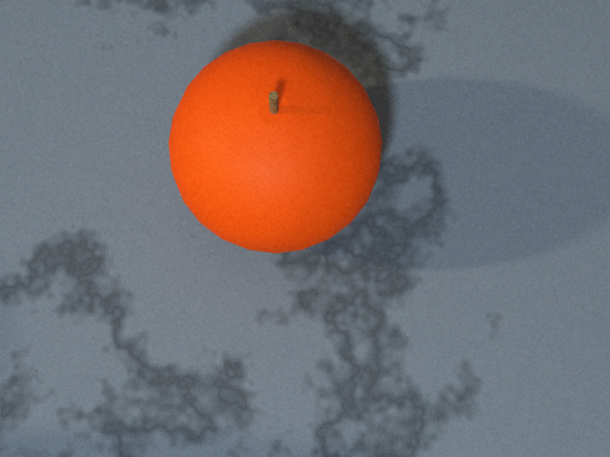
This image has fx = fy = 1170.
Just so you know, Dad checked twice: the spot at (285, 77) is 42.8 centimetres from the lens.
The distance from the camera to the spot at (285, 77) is 42.8 centimetres.
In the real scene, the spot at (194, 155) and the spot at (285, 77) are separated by 4.4 centimetres, point to point.
